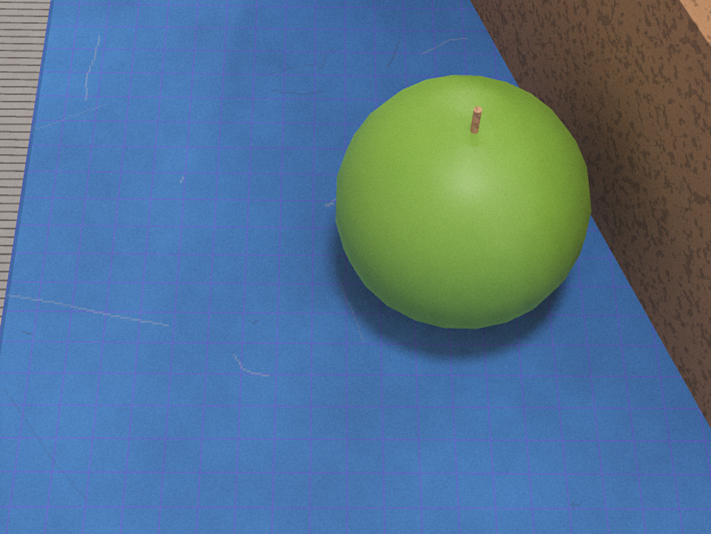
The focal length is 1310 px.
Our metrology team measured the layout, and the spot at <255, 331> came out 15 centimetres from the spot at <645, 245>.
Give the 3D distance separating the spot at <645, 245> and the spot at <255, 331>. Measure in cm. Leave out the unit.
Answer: 15
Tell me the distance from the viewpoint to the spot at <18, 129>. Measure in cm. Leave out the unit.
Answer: 173.9
